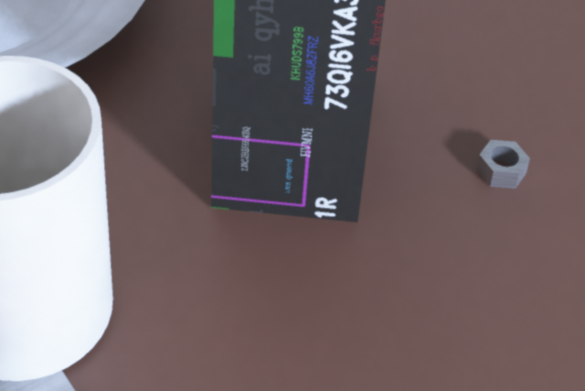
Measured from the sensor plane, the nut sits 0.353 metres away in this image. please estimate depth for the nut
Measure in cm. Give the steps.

Depth = 35.3 cm (from the question)
No estimate is needed, so the answer is 35.3 cm.
